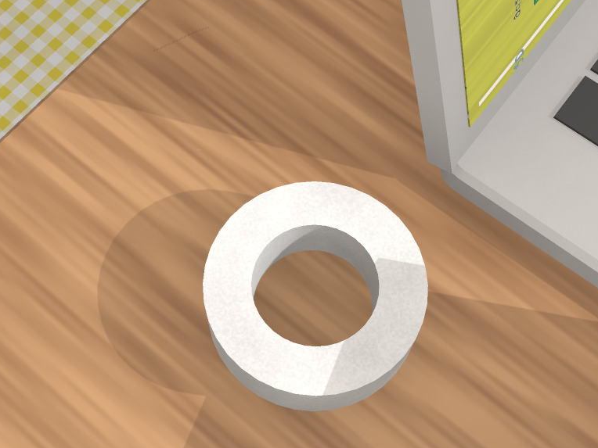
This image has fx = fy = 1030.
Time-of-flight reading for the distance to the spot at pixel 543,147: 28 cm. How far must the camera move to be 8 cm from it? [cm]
20 cm
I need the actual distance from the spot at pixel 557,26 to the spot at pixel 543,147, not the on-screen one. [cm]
3.6 cm
